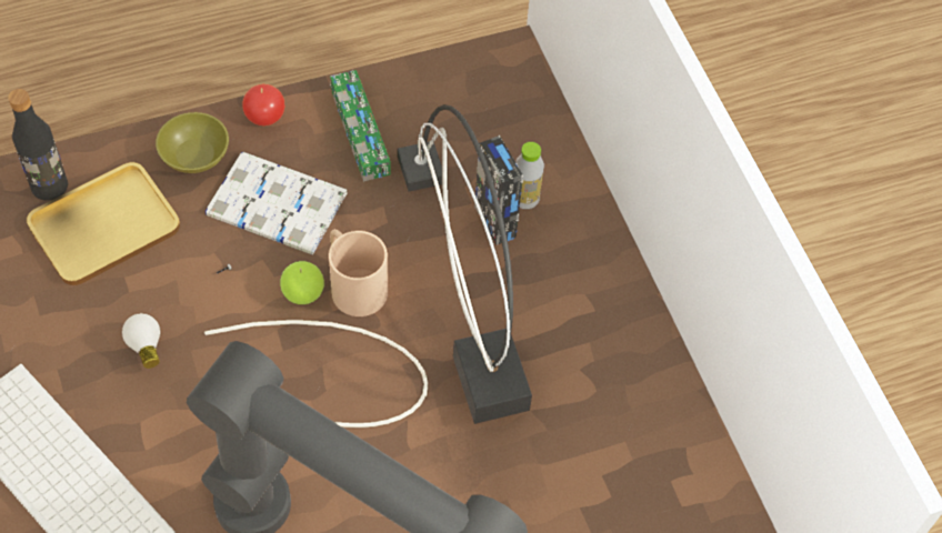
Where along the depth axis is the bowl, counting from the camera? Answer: 2.48 meters.
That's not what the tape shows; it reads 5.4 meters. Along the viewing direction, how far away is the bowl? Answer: 5.4 meters.
